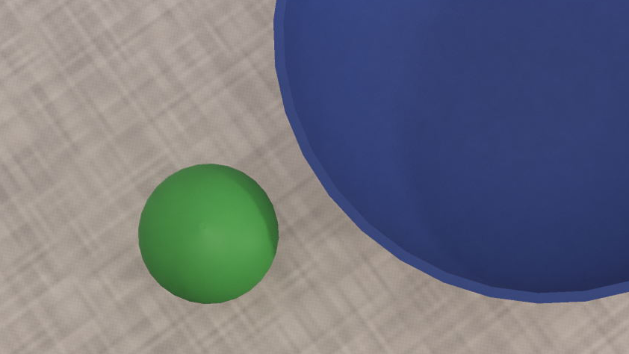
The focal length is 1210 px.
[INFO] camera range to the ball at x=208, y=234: 13.8 inches
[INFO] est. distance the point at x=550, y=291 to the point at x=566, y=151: 2.5 inches
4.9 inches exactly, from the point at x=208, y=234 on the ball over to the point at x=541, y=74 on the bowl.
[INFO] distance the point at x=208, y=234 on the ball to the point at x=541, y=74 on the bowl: 4.9 inches
